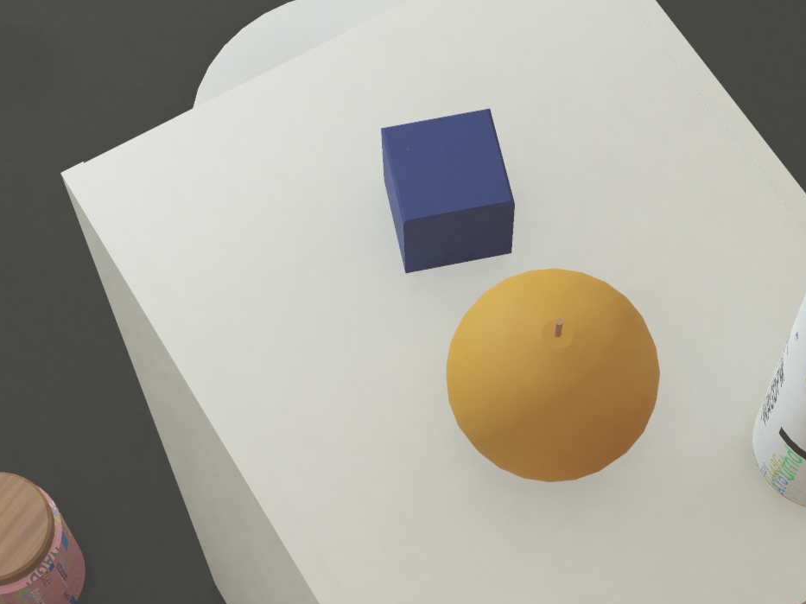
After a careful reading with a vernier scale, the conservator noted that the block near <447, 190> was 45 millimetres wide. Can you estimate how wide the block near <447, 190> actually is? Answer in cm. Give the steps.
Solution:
Real span = 4.5 cm (your figure)
So the width is 4.5 cm.
